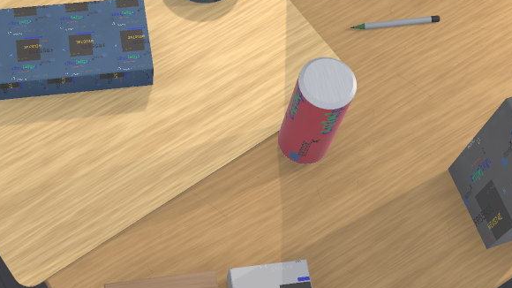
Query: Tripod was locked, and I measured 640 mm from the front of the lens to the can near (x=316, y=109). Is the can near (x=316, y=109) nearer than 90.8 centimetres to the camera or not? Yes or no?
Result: yes
